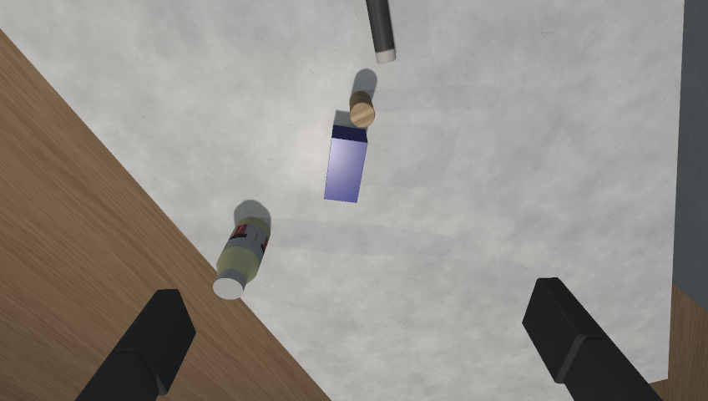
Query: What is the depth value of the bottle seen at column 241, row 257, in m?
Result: 0.343 metres
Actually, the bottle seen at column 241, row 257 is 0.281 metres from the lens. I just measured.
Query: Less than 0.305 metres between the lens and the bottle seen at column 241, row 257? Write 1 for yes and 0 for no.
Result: 1
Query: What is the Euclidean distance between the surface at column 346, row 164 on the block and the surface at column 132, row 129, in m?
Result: 0.192 metres
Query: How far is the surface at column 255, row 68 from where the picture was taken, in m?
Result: 0.263 metres
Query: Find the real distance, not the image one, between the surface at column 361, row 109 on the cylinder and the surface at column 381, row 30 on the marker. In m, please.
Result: 0.06 metres
